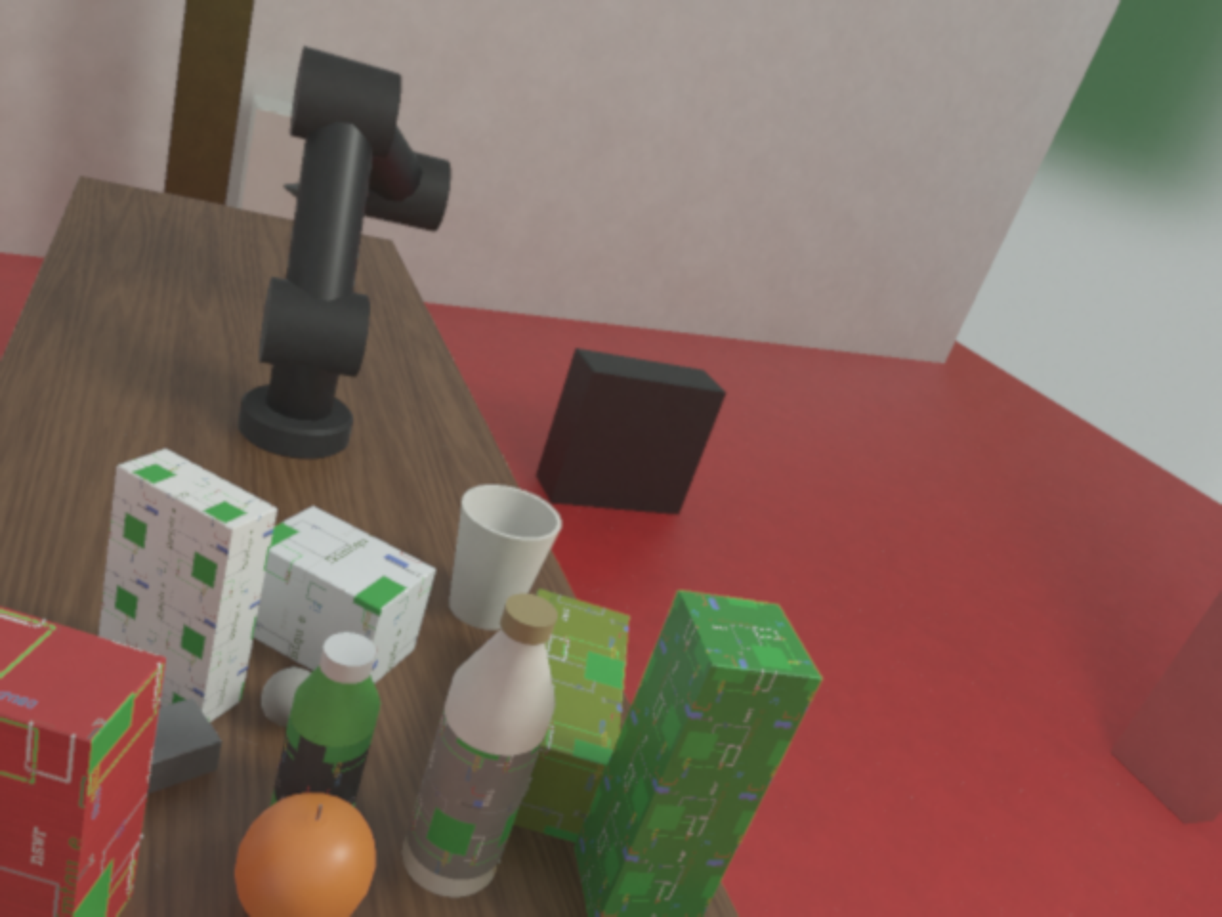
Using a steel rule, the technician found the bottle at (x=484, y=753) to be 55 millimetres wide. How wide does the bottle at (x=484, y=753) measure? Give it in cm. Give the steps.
Actual size = 5.5 cm (your figure)
Answer: 5.5 cm
